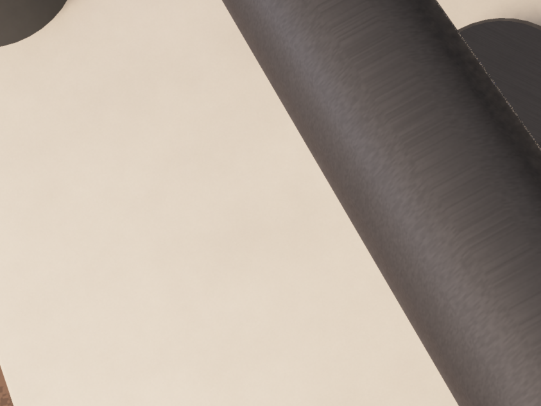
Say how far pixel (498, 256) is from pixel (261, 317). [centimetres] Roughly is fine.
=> 58 cm
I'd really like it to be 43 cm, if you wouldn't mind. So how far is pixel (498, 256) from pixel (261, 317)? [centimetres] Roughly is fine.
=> 58 cm
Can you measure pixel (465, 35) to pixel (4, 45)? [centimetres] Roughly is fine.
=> 27 cm
